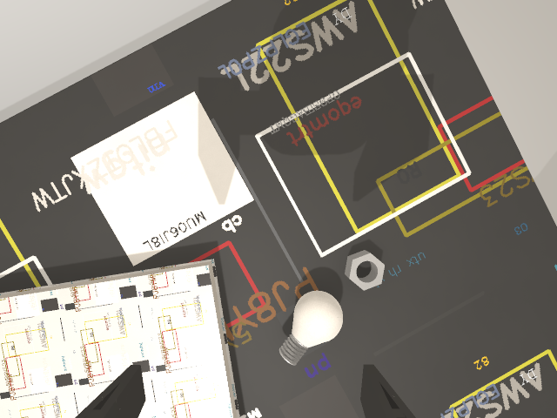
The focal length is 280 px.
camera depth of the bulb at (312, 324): 19.5 centimeters
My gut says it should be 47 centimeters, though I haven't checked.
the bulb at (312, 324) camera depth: 19.5 centimeters
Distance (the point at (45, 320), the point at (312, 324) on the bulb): 18.8 centimeters
